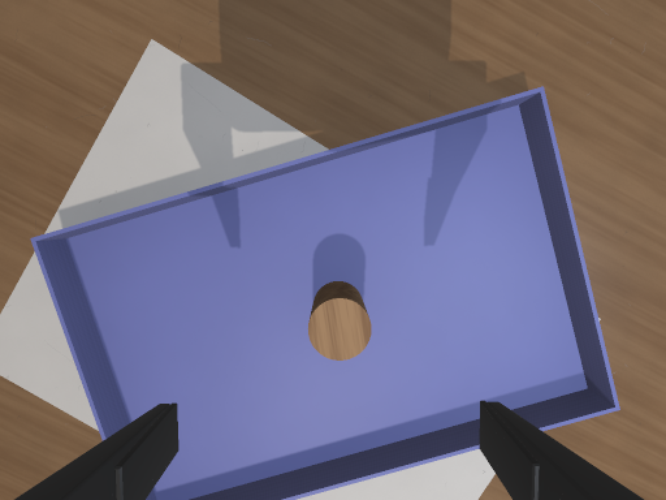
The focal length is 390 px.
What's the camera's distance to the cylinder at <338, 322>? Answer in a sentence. Relative to the camera, the cylinder at <338, 322> sits at a depth of 7 inches.
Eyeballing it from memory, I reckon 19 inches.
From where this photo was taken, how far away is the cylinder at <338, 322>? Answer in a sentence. Measured from the camera, the cylinder at <338, 322> is 7 inches away.
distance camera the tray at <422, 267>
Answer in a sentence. The z-distance from the camera to the tray at <422, 267> is 9 inches.
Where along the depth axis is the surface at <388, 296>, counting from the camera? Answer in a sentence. The surface at <388, 296> is at a depth of 9 inches.
